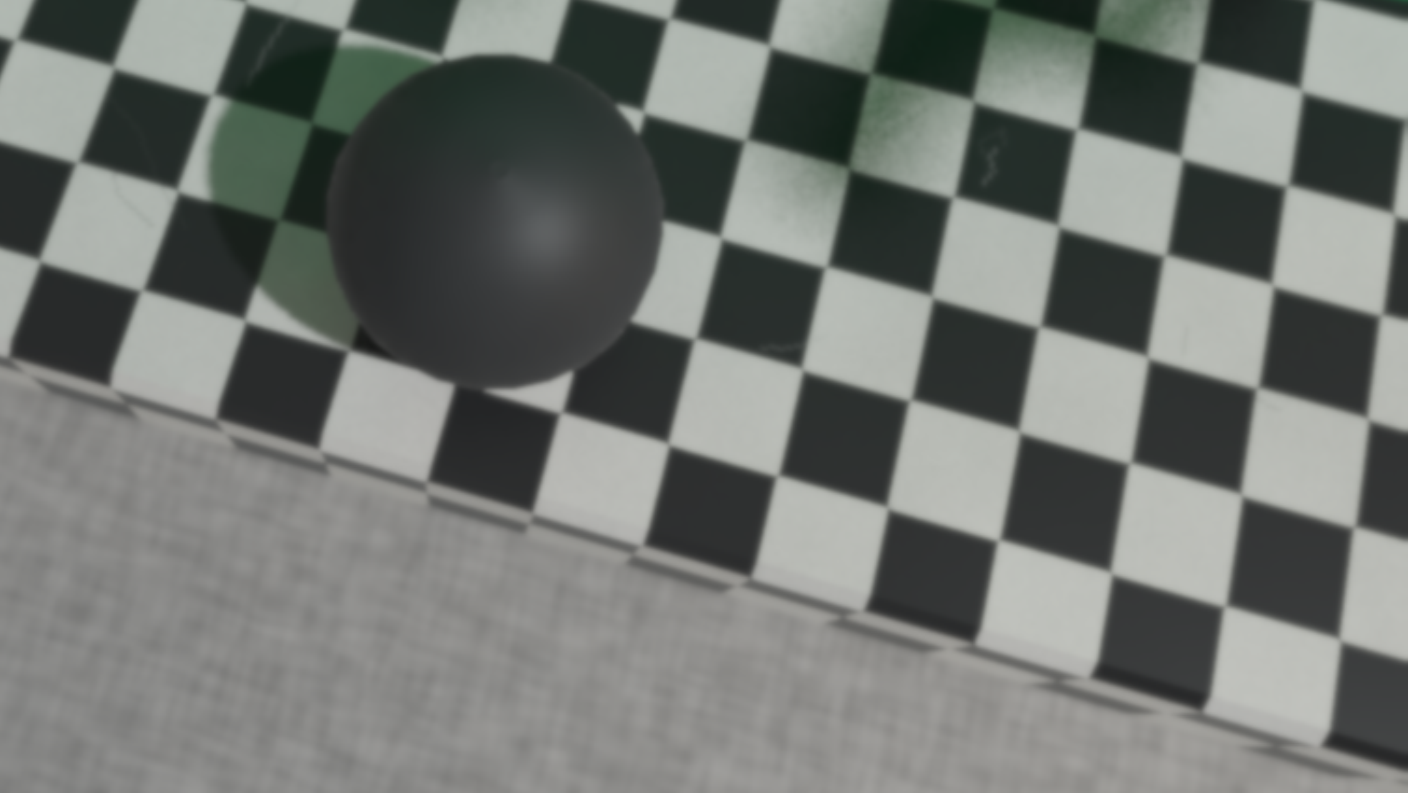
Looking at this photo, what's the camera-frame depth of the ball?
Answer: 19 cm
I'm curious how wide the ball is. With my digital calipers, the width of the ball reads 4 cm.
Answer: 4 cm
